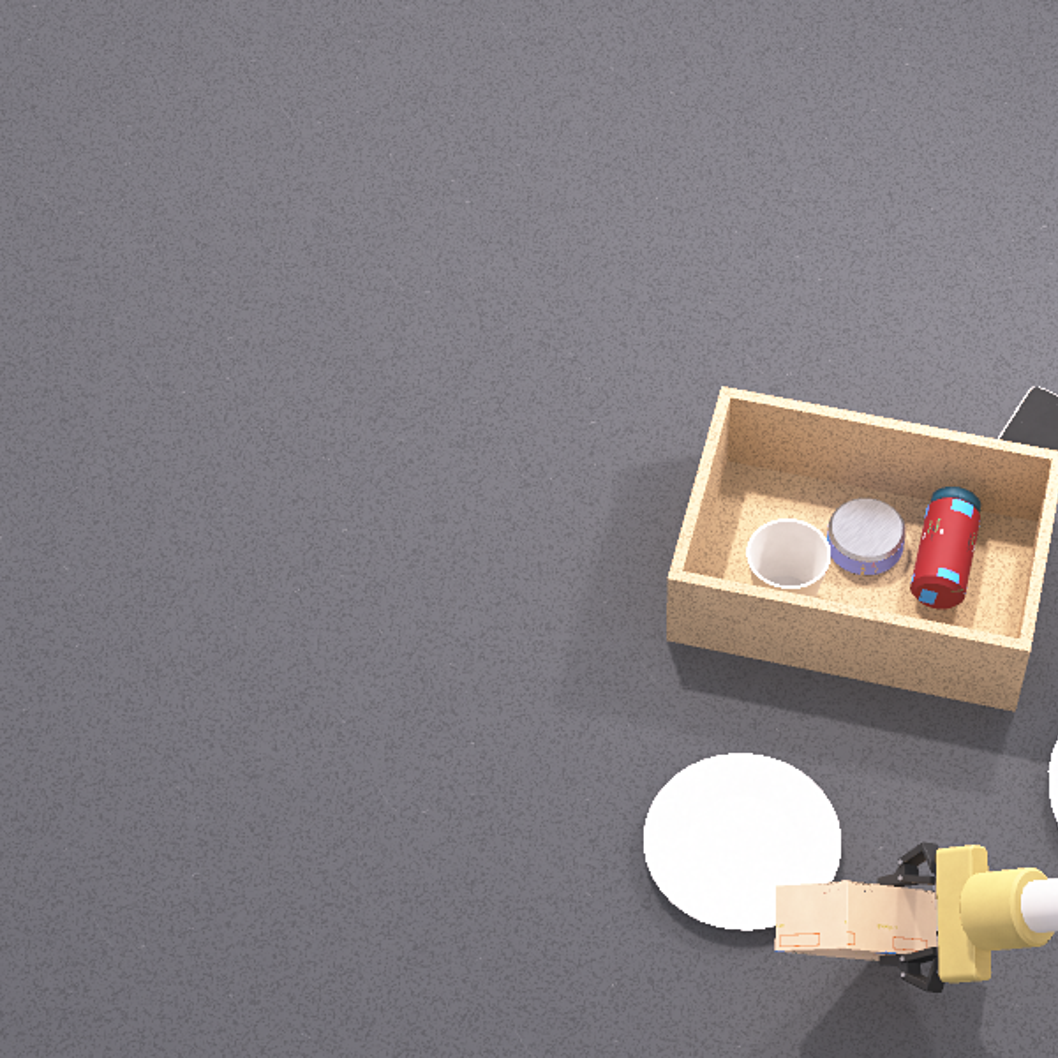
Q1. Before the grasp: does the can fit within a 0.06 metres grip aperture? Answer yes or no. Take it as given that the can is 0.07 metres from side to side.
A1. no

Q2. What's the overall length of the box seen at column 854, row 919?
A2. 0.13 metres

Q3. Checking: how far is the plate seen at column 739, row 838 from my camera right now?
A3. 2.19 metres

